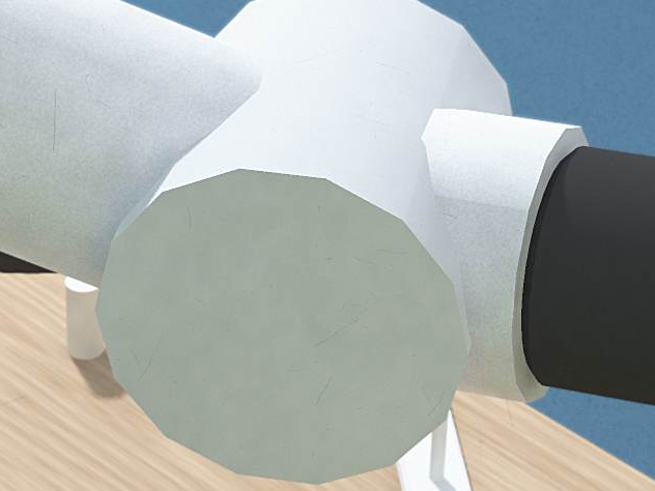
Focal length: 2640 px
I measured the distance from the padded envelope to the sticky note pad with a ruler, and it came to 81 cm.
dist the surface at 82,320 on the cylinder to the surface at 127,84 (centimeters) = 60.4
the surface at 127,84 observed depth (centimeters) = 70.3
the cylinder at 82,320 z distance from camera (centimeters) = 129.9
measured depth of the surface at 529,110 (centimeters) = 278.7
